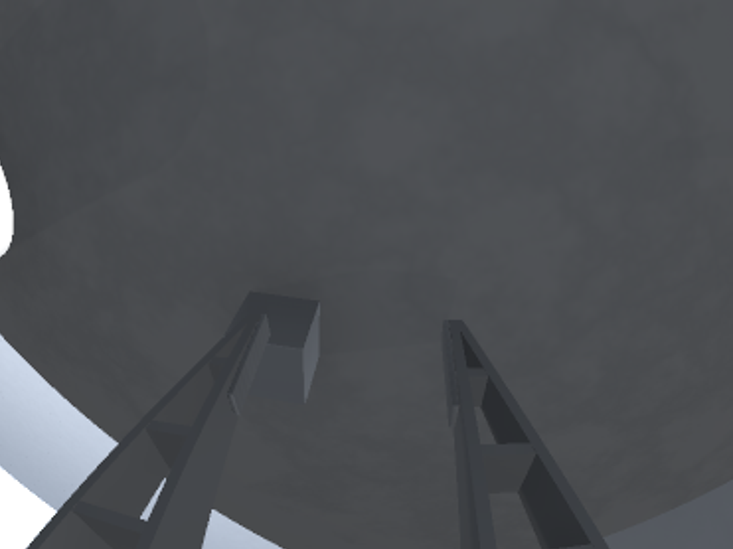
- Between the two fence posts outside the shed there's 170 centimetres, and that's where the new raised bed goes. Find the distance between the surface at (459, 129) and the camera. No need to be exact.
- 13 centimetres
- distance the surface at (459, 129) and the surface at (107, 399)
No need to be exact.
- 26 centimetres
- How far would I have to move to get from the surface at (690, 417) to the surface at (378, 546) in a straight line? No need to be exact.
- 26 centimetres
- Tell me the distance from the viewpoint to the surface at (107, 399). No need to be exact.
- 24 centimetres
